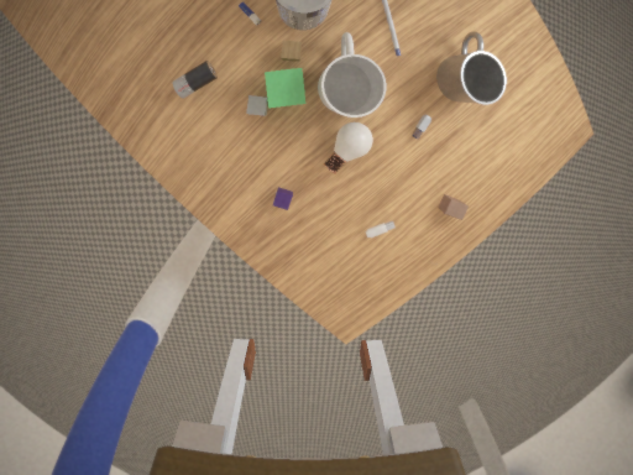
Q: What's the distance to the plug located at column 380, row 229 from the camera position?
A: Approximately 533 mm.
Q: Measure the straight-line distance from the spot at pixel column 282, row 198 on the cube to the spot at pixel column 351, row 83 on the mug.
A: Somewhere around 208 mm.
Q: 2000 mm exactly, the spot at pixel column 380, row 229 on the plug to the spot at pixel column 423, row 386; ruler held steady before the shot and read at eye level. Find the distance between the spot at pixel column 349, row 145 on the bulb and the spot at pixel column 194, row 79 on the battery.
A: I get 246 mm.
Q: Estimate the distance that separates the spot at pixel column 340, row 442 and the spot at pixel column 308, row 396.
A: I get 778 mm.
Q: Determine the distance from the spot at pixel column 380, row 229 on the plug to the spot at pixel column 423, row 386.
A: I'll go with the given 2000 mm.
